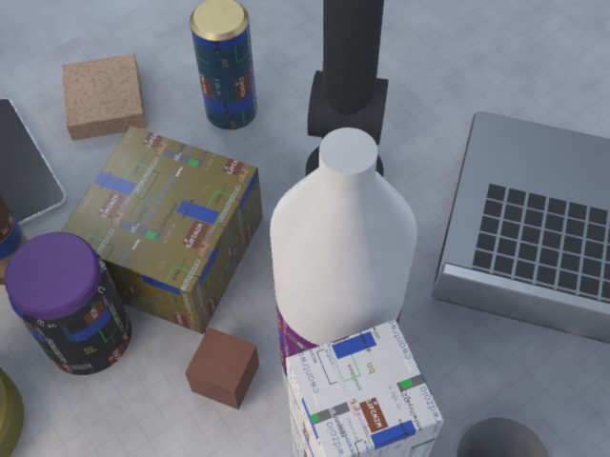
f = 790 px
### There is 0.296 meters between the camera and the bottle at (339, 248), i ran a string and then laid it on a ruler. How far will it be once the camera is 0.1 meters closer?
0.196 meters.

